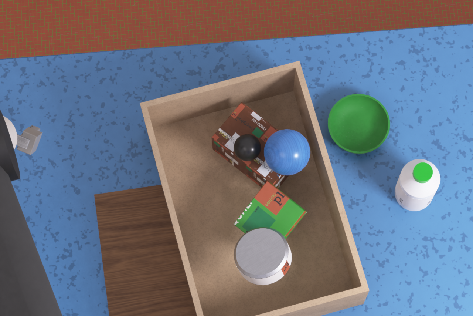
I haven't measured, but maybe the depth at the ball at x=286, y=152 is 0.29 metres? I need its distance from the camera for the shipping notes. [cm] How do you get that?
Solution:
True size ≈ 7.1 cm
Edge pixels: (270, 168), (303, 136)
Size in the image = √((303 − 270)² + (168 − 136)²) = 46 px
Focal length ≈ 1400 px
Distance from the camera = focal length × true size ÷ size in the image = 1400 × 7.1 ÷ 46 = 216.1 cm
